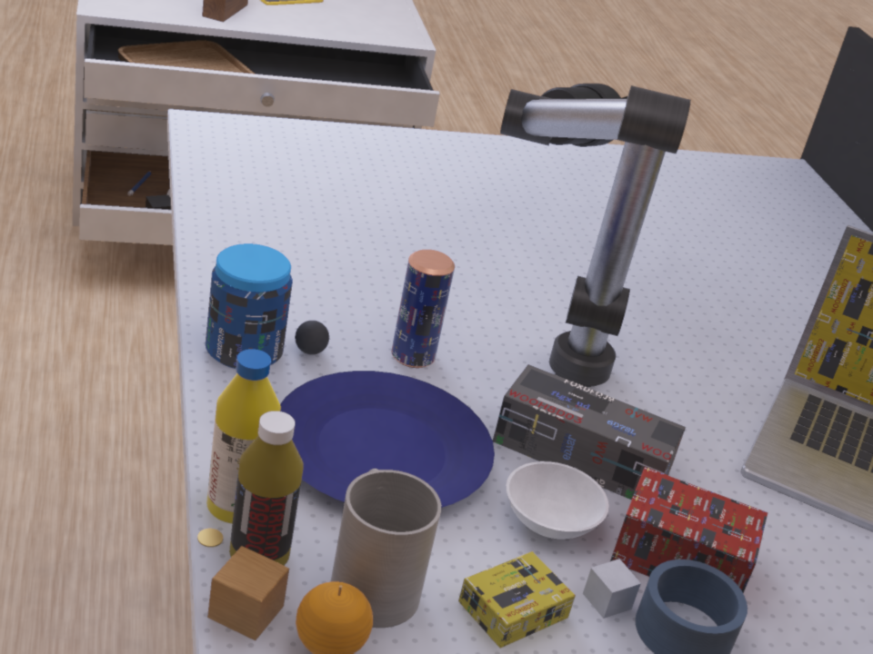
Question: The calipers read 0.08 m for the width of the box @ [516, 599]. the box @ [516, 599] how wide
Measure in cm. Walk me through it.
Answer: Physical size ≈ 8.0 cm (given)
So the width is 8.0 cm.
